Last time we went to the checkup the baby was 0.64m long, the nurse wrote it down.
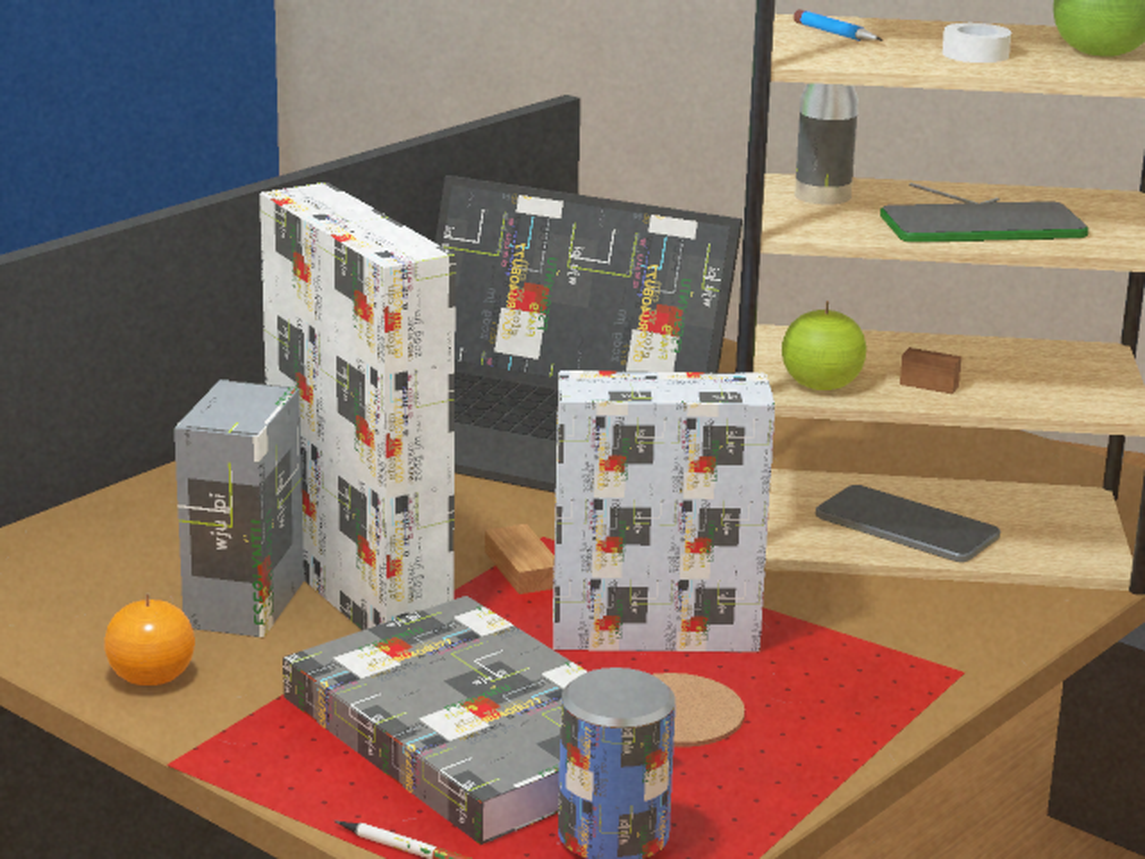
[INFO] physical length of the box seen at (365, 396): 0.33m
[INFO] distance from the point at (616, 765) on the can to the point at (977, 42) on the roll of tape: 0.66m
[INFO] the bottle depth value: 1.89m
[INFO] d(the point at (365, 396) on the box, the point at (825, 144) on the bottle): 0.44m
